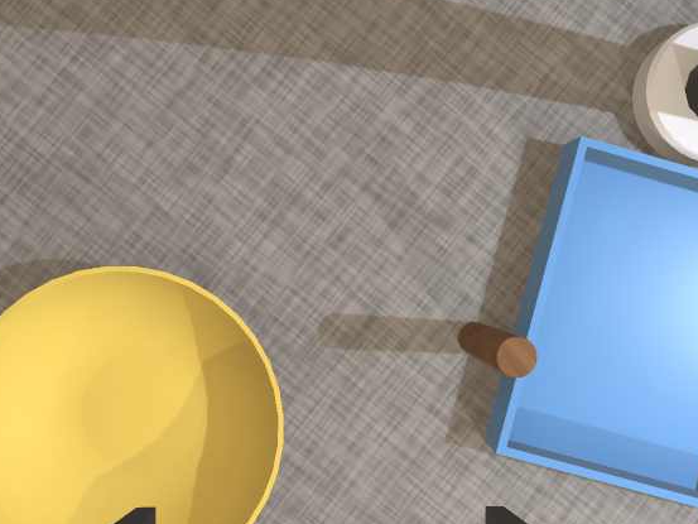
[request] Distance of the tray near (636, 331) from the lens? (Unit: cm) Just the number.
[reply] 39.7
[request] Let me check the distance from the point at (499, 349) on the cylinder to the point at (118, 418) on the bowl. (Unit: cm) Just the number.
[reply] 23.8
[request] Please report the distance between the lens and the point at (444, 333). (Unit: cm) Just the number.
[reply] 39.5
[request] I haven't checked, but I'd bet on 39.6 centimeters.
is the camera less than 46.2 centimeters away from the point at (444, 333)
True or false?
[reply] true
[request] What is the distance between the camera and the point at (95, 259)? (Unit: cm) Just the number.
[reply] 38.6
